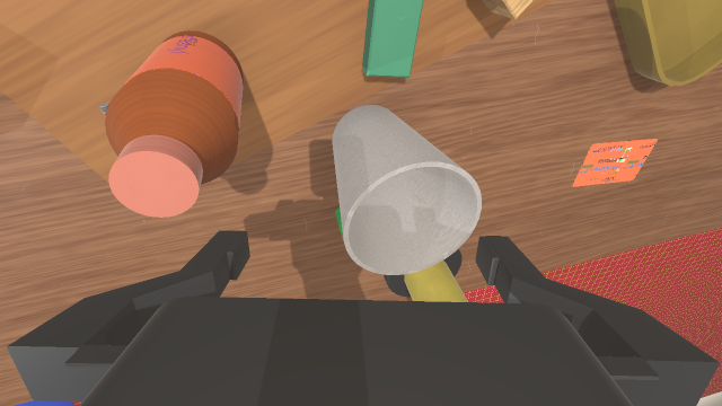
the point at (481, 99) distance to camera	0.3 metres
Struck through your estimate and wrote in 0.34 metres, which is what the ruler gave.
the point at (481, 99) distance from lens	0.34 metres
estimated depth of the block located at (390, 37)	0.27 metres
